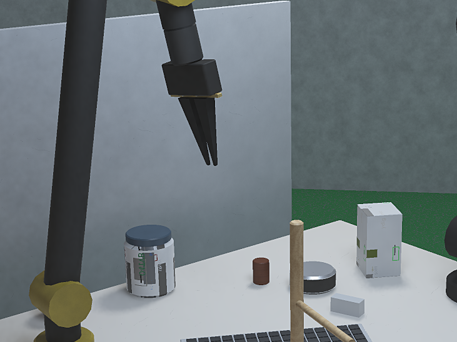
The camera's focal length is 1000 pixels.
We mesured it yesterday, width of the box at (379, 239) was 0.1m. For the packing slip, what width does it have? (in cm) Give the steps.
True size = 10.0 cm (as stated)
There's nothing to calculate: the width is 10.0 cm.
